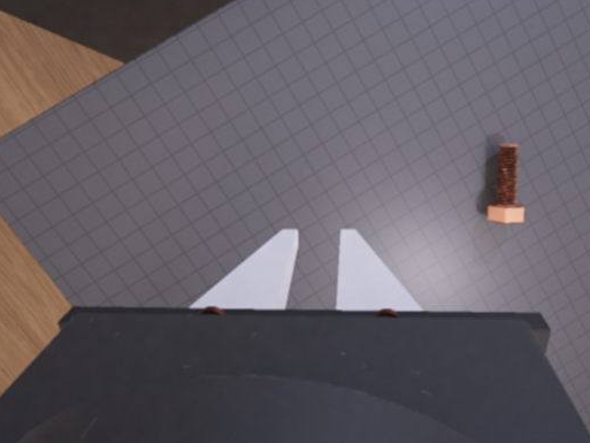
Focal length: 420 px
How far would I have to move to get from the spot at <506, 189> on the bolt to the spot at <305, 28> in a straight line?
They're about 23.9 cm apart.
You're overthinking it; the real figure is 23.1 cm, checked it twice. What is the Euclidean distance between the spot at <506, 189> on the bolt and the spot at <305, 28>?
Straight line: 23.1 cm.
